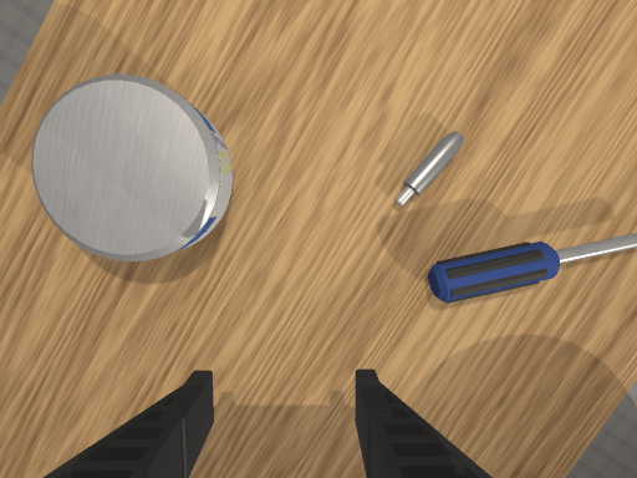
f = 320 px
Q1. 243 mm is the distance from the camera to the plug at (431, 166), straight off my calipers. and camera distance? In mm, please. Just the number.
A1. 243

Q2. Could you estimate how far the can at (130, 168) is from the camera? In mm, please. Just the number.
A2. 203

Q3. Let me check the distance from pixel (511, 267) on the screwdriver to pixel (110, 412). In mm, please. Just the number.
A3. 341

